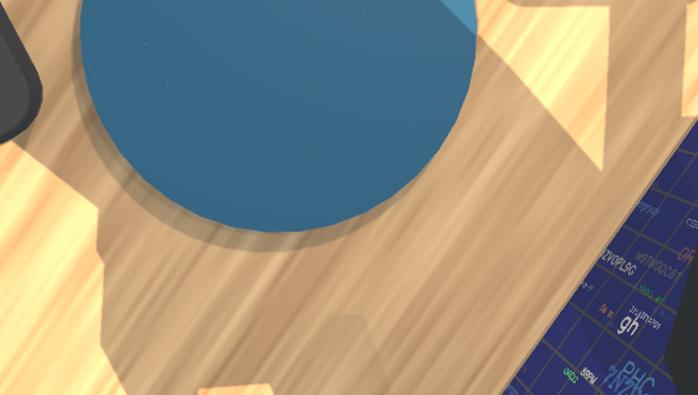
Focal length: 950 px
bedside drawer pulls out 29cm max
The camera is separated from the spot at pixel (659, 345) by 62cm.
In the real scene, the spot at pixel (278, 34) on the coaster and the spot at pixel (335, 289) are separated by 6cm, point to point.
